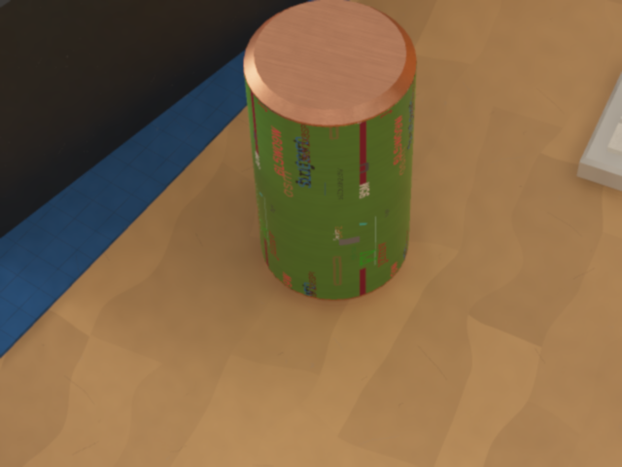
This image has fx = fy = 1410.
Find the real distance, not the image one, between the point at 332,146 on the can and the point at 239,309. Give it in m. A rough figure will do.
About 0.11m.

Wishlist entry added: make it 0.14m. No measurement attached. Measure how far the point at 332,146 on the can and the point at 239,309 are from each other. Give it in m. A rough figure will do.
Just about 0.11m.

